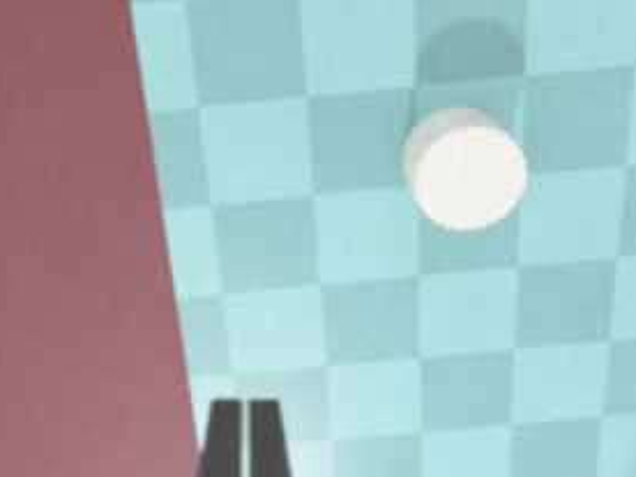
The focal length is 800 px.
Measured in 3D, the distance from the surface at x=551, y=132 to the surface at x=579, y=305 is 8.1 cm.
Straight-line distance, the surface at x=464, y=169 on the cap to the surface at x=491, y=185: 1.2 cm.
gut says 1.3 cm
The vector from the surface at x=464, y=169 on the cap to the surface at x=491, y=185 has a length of 1.2 cm.
